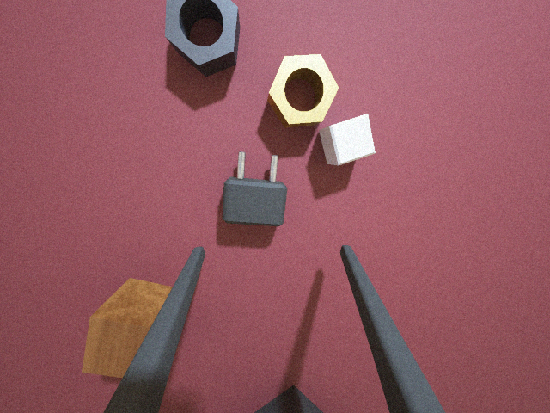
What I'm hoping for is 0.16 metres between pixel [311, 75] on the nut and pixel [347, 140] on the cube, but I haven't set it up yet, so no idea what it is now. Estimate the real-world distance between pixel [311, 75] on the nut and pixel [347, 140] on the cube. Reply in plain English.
They're about 0.04 metres apart.
